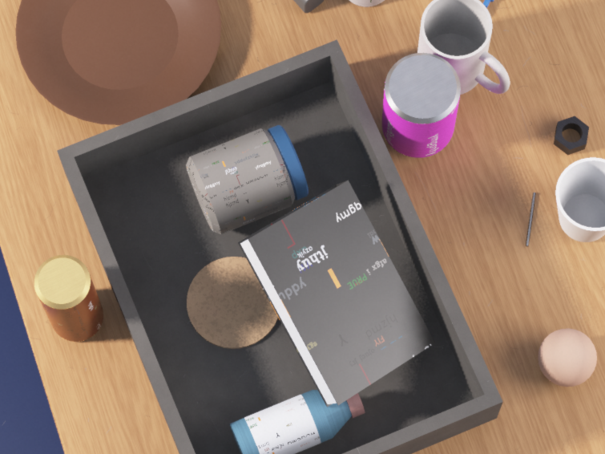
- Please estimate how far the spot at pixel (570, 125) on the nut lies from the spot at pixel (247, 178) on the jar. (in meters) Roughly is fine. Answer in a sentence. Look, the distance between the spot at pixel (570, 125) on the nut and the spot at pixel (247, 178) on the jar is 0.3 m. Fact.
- The distance from the spot at pixel (570, 125) on the nut to the spot at pixel (247, 178) on the jar is 0.3 m.
